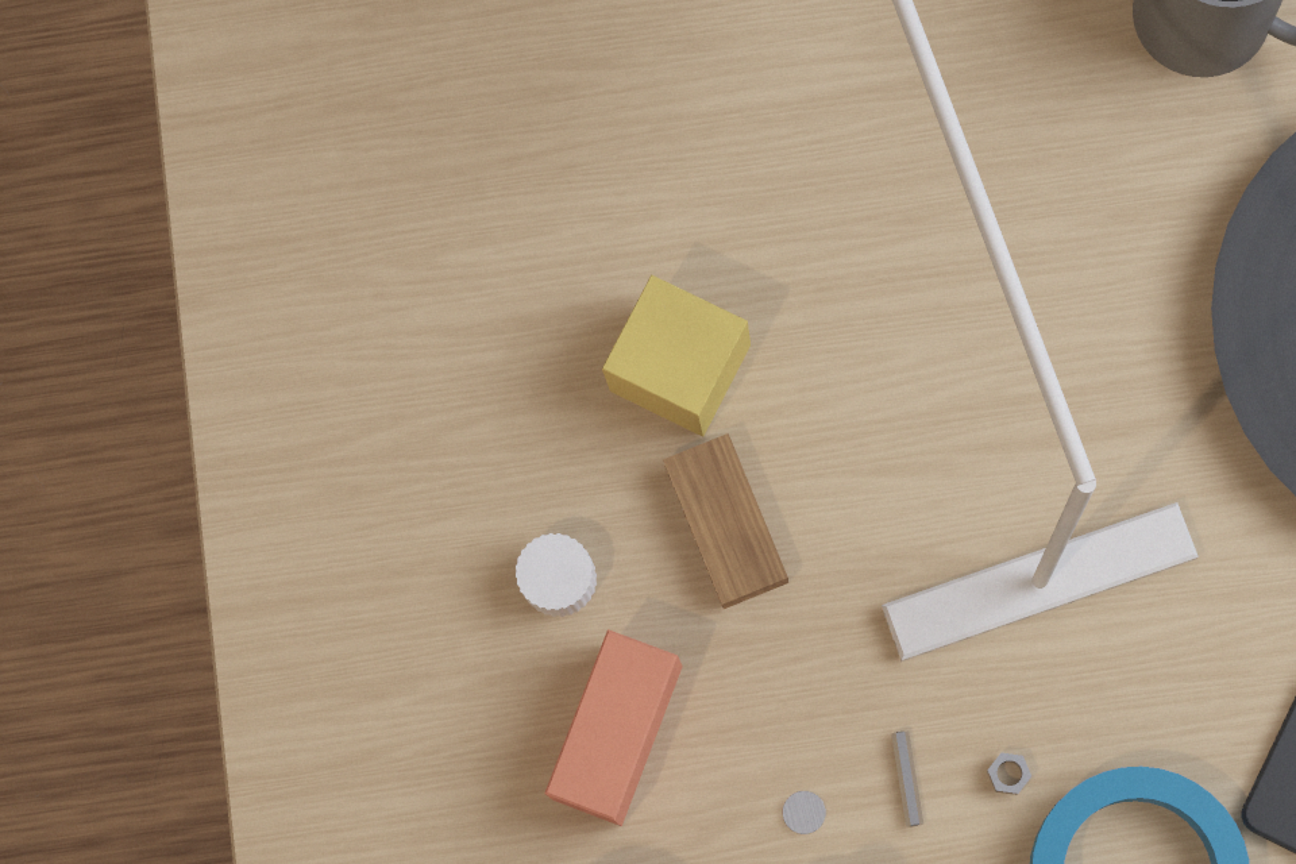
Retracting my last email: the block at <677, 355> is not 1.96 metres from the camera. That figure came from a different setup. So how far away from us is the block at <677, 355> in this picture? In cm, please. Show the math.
True size ~ 6.4 cm
Edges: (622, 328), (731, 382)
Apparent size = sqrt((731 - 622)**2 + (382 - 328)**2) = 122 px
Focal length ~ 2830 px
Distance from the camera = focal length * true size / apparent size = 2830 * 6.4 / 122 = 148.5 cm
